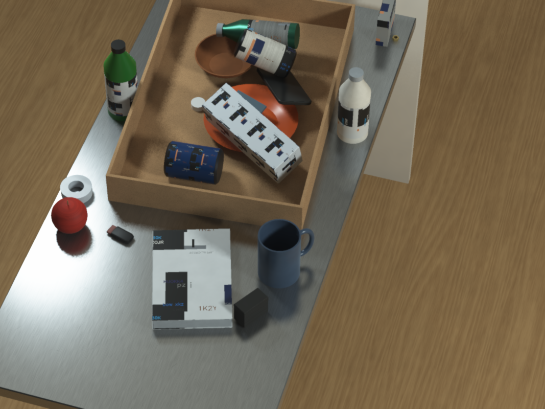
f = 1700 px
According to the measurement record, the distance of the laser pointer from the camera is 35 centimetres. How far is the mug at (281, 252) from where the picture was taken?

approx. 323 centimetres

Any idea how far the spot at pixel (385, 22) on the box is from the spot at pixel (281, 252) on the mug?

approx. 71 centimetres

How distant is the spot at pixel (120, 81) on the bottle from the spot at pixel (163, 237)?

approx. 37 centimetres

